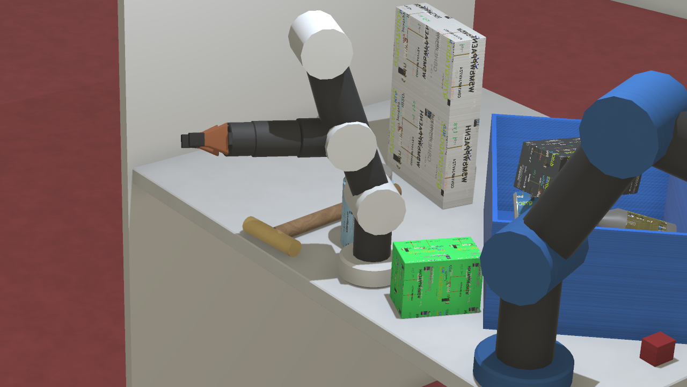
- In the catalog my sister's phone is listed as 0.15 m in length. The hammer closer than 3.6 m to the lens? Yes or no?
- yes
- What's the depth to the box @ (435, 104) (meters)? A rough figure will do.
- Somewhere near 2.6 m.
